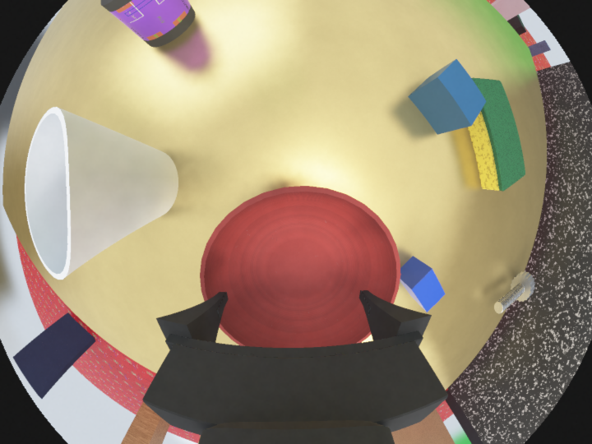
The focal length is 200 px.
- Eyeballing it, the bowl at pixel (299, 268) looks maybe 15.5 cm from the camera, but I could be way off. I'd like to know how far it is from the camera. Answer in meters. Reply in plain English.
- Maybe 0.152 metres.
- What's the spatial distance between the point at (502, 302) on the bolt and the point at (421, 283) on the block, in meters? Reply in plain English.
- About 0.207 metres apart.
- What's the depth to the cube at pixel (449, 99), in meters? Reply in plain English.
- That's 0.093 metres.
